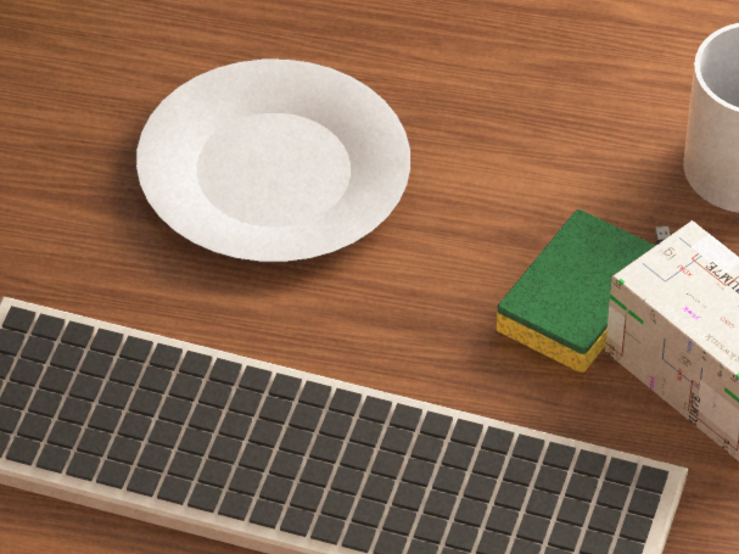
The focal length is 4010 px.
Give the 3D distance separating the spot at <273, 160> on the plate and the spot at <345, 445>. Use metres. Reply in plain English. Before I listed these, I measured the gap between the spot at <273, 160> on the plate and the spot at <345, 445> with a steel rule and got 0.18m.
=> Straight-line distance, the spot at <273, 160> on the plate to the spot at <345, 445>: 0.18m.
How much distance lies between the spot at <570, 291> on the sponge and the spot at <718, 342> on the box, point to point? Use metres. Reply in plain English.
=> Between the spot at <570, 291> on the sponge and the spot at <718, 342> on the box, the distance is 0.09m.
